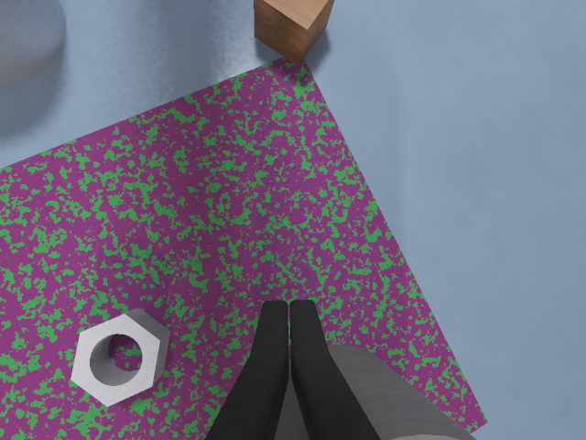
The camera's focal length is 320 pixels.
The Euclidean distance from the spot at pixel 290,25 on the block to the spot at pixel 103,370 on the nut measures 0.21 m.
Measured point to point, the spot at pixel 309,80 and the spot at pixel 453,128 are 0.102 m apart.
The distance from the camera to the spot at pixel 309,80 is 0.209 m.
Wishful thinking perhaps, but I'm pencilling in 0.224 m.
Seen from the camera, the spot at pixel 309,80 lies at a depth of 0.209 m.
